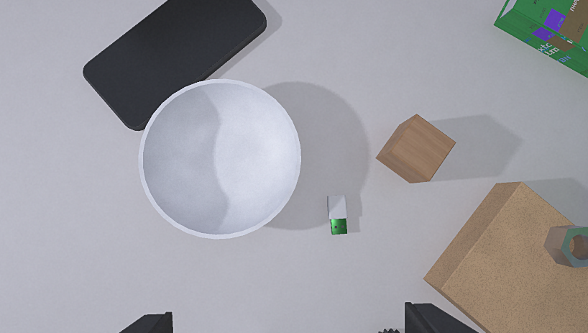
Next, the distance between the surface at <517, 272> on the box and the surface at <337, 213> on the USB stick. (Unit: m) 0.131
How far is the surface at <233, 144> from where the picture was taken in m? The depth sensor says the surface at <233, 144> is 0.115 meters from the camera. 0.115
